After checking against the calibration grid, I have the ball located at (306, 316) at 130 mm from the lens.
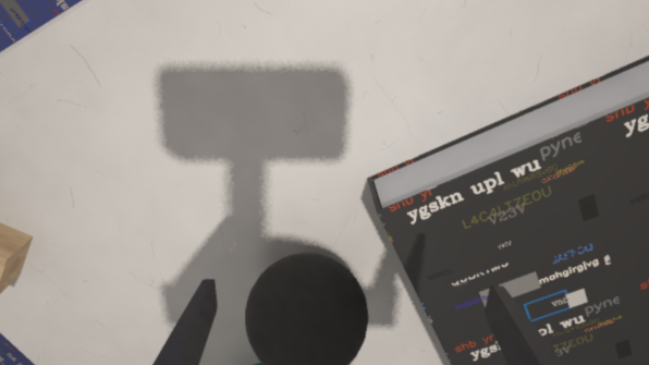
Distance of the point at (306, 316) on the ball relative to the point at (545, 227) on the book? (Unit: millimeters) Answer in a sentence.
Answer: Between the point at (545, 227) on the book and the point at (306, 316) on the ball, the distance is 80 mm.
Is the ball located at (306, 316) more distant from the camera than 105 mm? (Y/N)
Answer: Y
